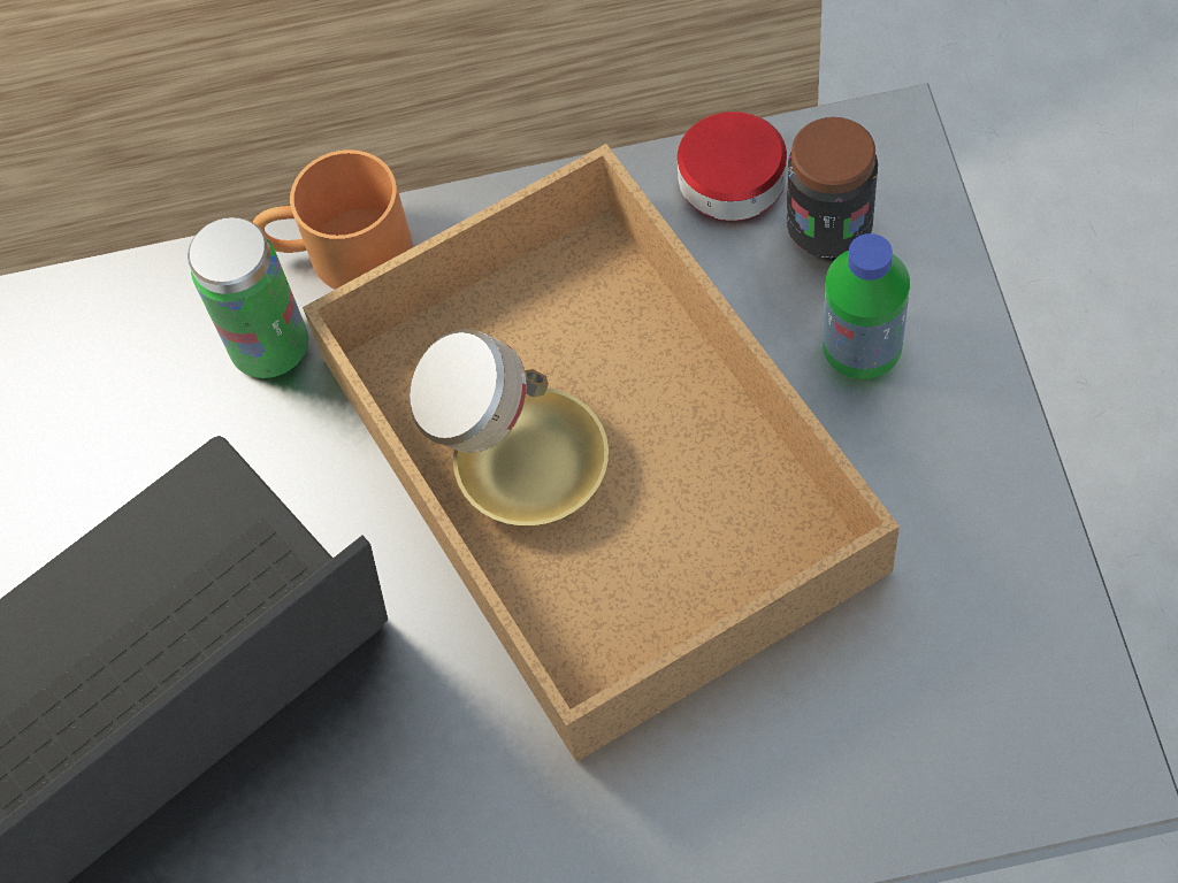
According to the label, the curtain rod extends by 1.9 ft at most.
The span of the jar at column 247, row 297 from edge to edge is 0.2 ft.
